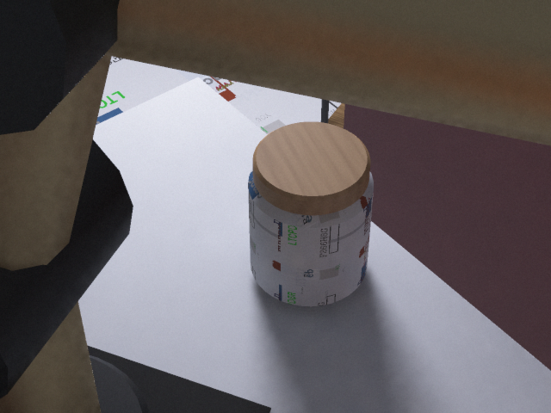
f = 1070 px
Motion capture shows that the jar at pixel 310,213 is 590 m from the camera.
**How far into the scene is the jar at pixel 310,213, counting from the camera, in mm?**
It looks closer to 593 mm, so I'd double-check that 590 m.

